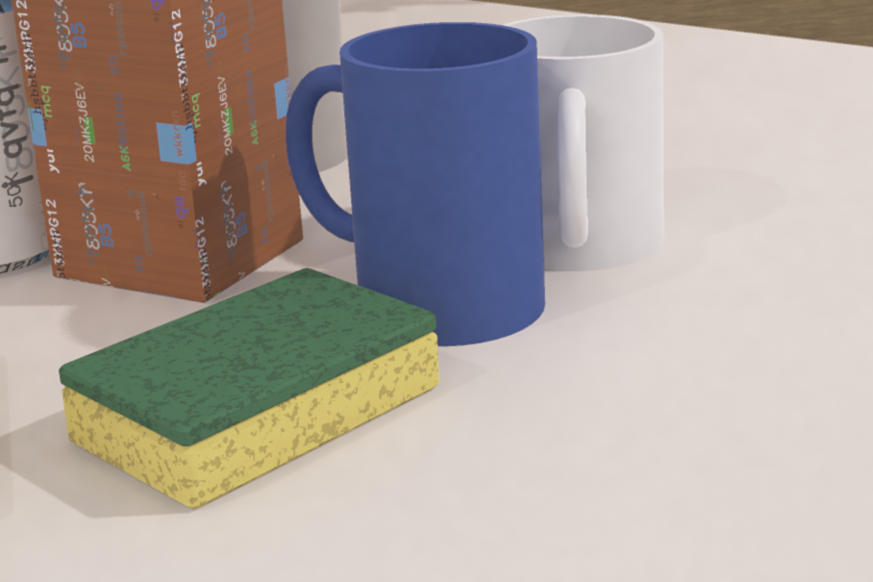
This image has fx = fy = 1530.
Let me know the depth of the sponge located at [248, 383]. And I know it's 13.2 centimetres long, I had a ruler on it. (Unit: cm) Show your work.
Physical size: about 13.2 cm (your figure)
Opposite edges: (91, 452), (433, 314)
Apparent size = sqrt((433 - 91)^2 + (452 - 314)^2) = 369 px
Distance = focal length * physical size / apparent size = 1530 * 13.2 / 369 = 54.7 cm
